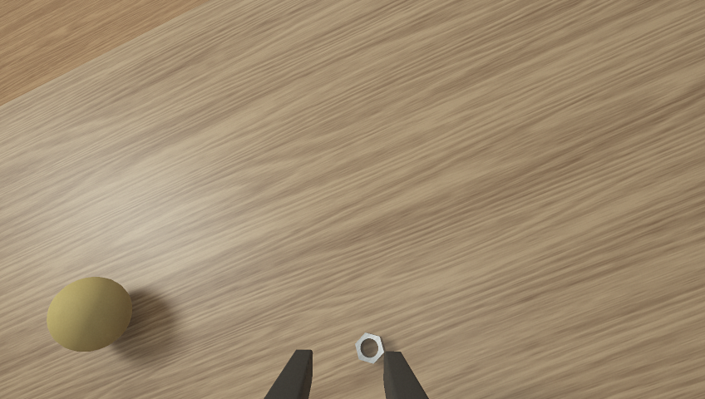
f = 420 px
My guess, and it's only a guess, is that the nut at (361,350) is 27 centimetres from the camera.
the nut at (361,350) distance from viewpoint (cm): 20.5
